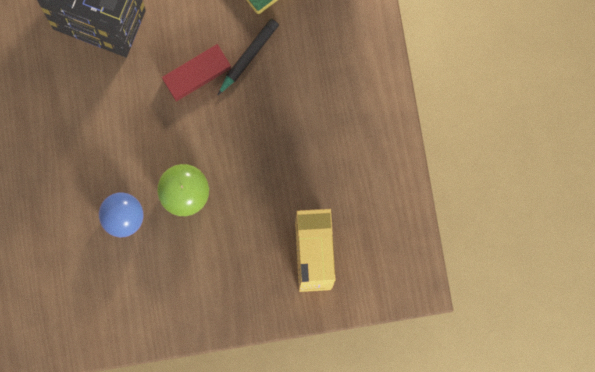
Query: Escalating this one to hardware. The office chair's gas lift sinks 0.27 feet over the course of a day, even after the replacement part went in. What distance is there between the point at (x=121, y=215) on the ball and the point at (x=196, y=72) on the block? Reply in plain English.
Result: From the point at (x=121, y=215) on the ball to the point at (x=196, y=72) on the block it is 0.7 feet.
